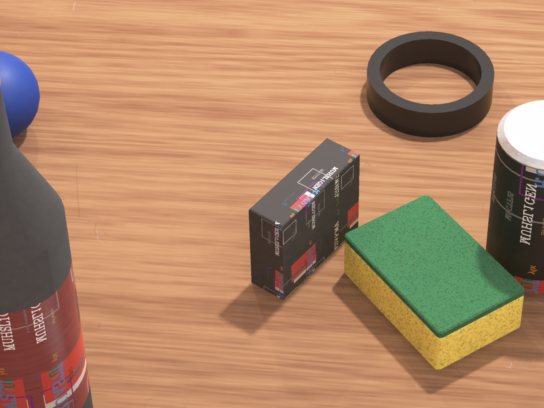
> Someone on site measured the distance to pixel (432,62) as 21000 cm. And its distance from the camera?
I think there's been a mix-up: it looks like 134.1 cm, not 21000 cm.
